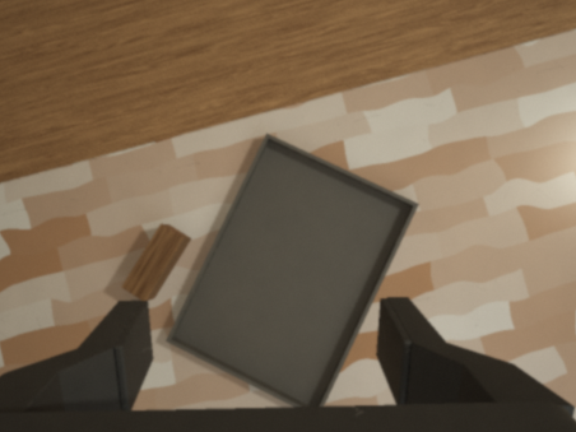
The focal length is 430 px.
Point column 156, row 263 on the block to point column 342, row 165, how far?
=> 8.4 in.
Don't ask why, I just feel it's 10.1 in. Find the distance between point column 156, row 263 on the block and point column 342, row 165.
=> 8.4 in.
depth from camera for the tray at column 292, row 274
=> 17.4 in.
